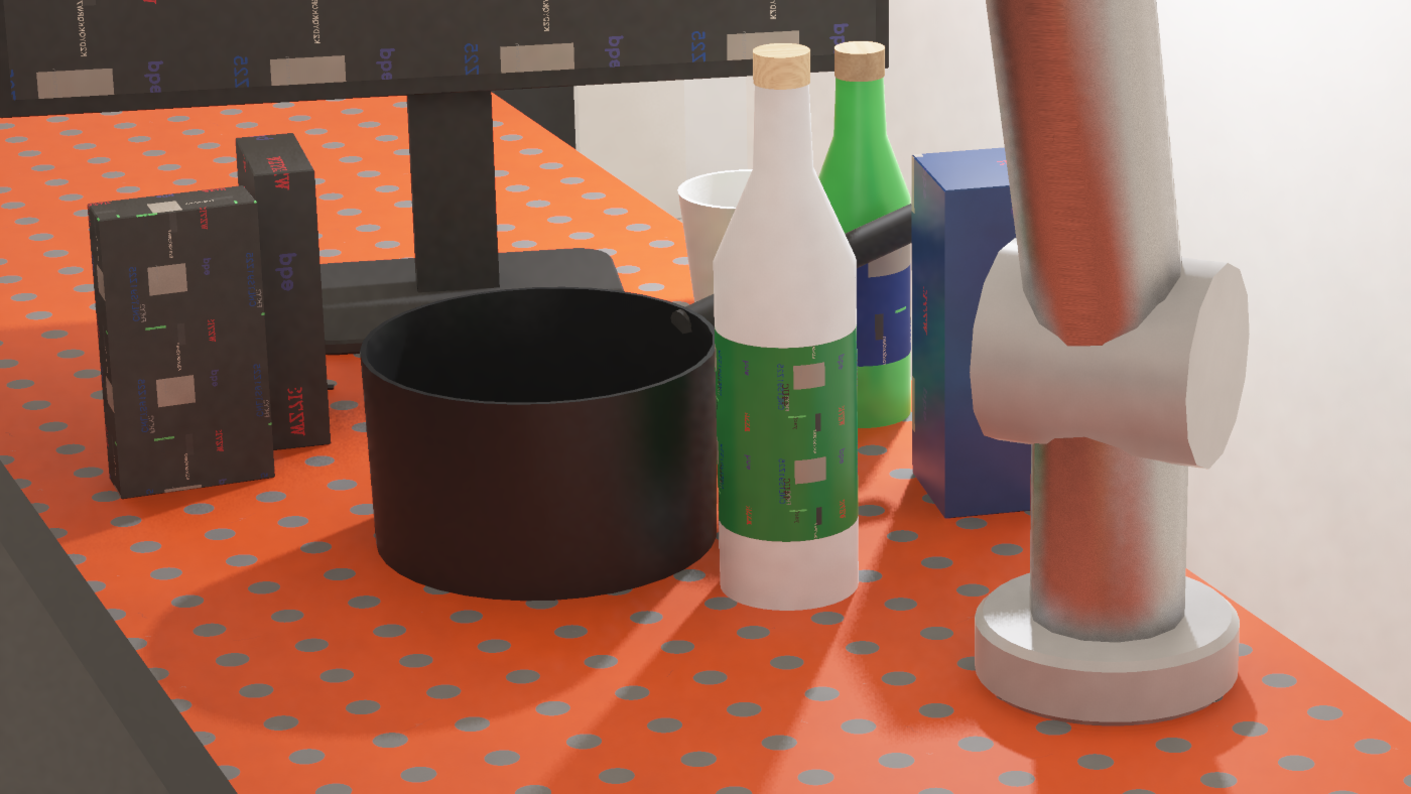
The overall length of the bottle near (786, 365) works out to 0.31 m.
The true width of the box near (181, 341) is 0.1 m.
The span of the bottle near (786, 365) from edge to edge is 0.07 m.
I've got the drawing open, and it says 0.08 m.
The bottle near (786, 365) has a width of 0.08 m.
